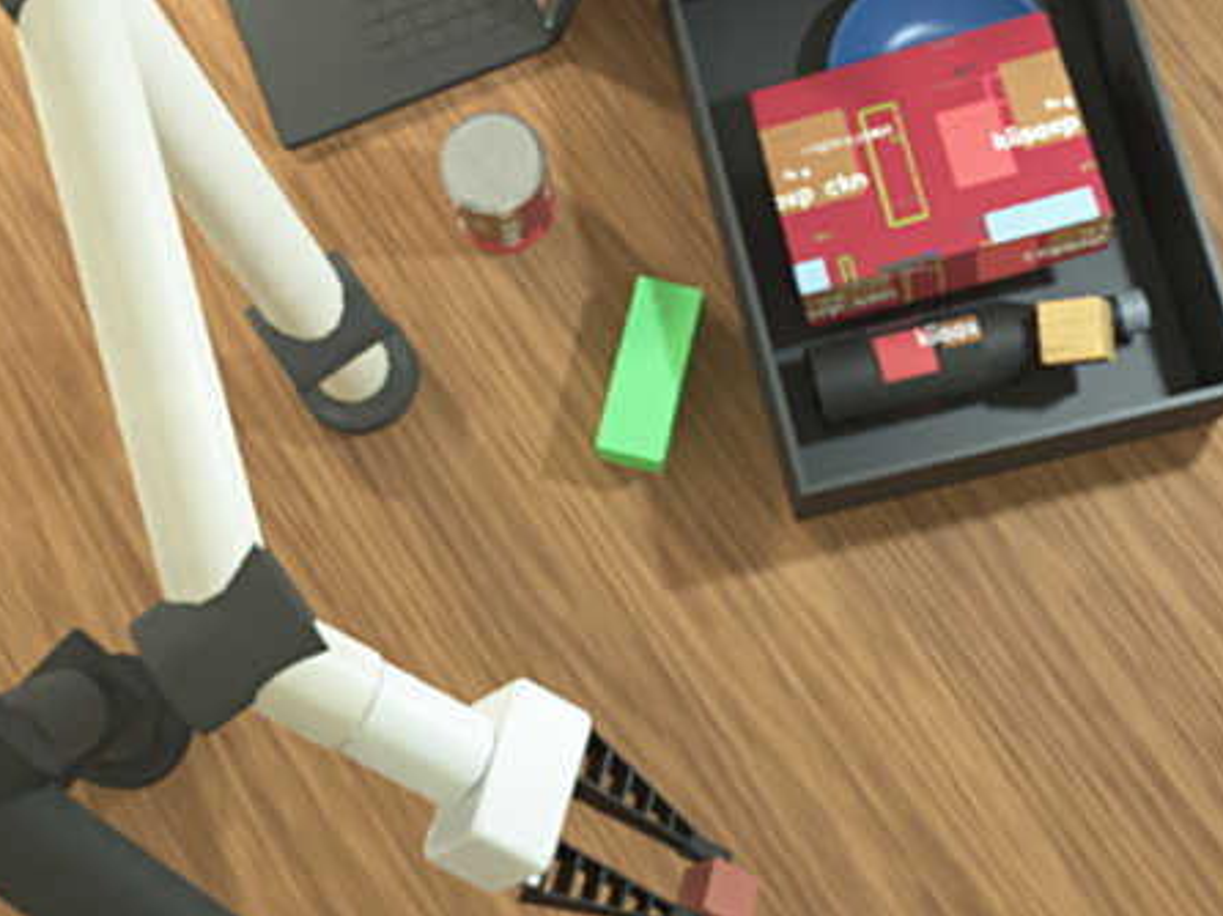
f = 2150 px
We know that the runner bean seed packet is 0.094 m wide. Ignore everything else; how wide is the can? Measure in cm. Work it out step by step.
Distance from the camera ~ 146.9 cm
Opposite edges: (447, 199), (546, 166)
Apparent span = sqrt((546 - 447)**2 + (199 - 166)**2) = 104 px
True span = distance from the camera * apparent span / focal length = 146.9 * 104 / 2150 = 7.1 cm
